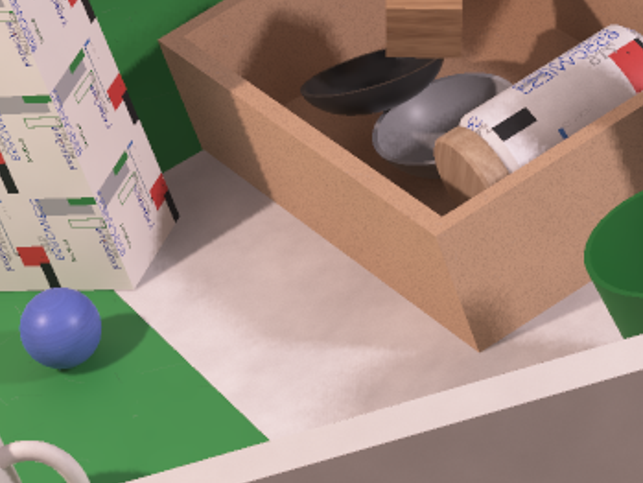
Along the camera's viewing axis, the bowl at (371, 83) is 2.23 m out.
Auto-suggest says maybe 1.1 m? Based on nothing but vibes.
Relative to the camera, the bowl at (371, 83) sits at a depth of 2.23 m.
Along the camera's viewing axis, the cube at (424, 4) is 2.16 m out.
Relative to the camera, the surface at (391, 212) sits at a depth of 2.05 m.
